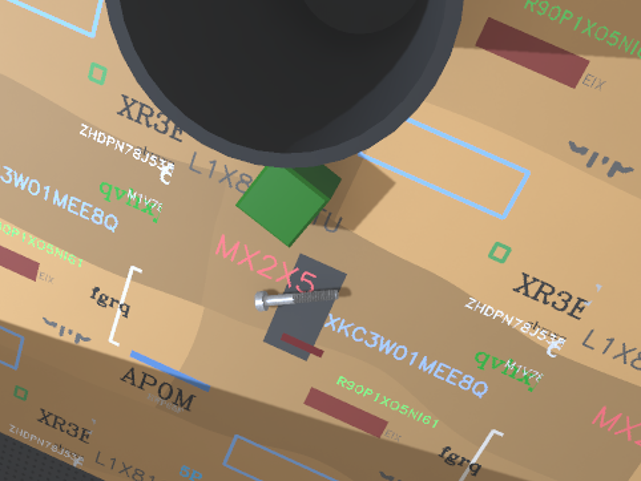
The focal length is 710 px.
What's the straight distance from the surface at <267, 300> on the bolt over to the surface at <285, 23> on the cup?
approx 107 millimeters
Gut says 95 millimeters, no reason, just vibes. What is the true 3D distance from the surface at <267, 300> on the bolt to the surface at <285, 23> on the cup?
Estimated: 107 millimeters.
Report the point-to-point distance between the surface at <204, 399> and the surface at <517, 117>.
The distance is about 170 millimeters.
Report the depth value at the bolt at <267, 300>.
About 267 millimeters from the camera.
